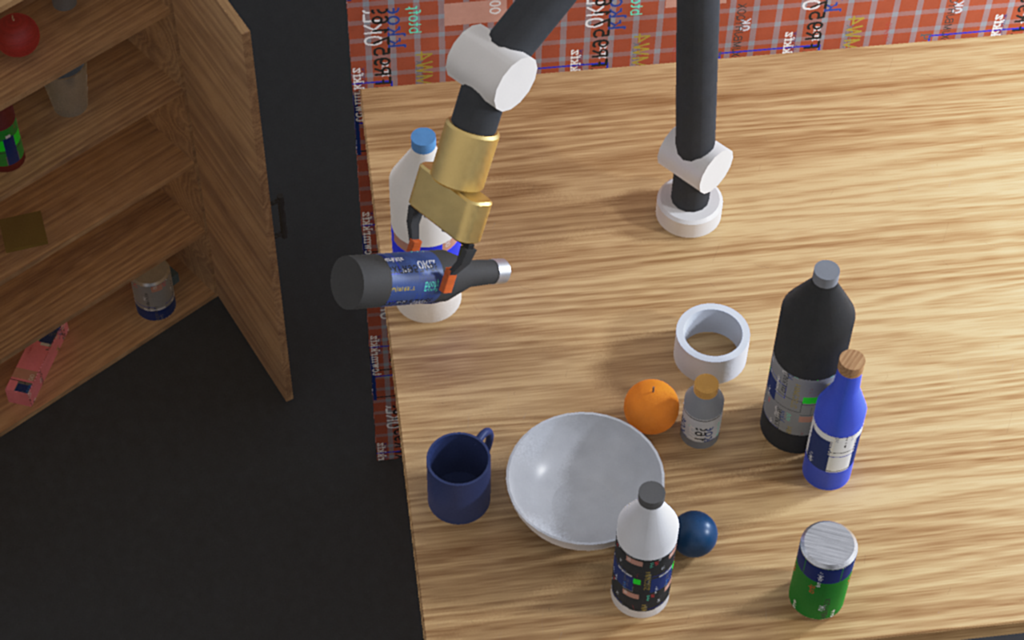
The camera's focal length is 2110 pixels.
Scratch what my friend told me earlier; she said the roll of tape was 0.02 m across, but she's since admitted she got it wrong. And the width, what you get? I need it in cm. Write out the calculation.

Distance ≈ 268.8 cm
Opposite edges: (675, 338), (747, 347)
Apparent size = √((747 - 675)² + (347 - 338)²) = 73 px
Actual size = distance × apparent size / focal length = 268.8 × 73 / 2110 = 9.3 cm
